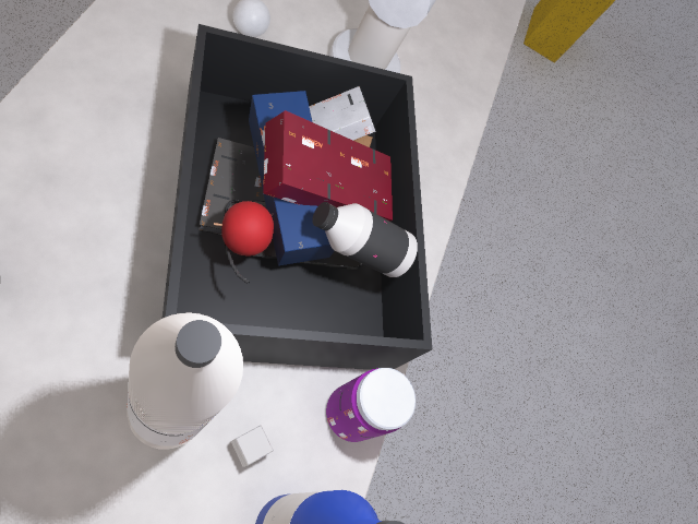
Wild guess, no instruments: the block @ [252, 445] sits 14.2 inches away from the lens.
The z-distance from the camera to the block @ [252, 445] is 25.3 inches.
